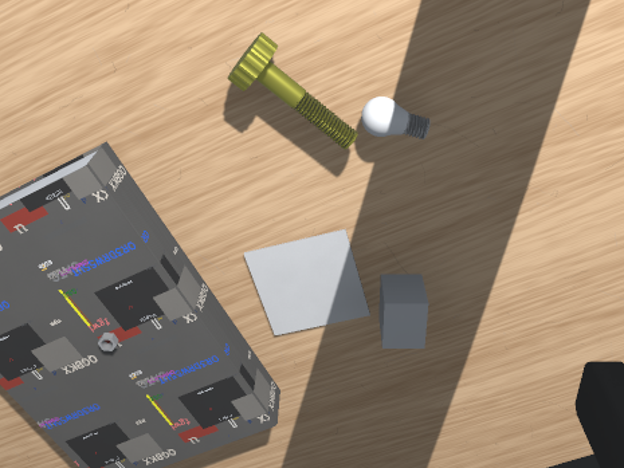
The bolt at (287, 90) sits 330 mm from the camera.
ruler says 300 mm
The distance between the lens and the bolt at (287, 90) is 300 mm.
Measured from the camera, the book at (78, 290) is 342 mm away.
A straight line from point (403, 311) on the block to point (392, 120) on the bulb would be 102 mm long.
